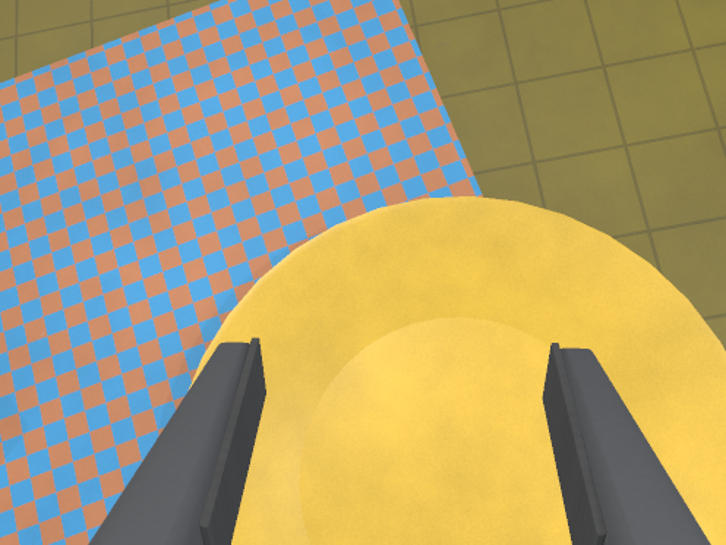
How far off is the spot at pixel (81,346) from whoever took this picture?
316 mm

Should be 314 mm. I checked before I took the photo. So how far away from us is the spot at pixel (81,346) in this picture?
314 mm

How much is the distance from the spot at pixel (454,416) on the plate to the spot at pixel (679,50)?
187 mm

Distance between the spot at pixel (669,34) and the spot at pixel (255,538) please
271 mm

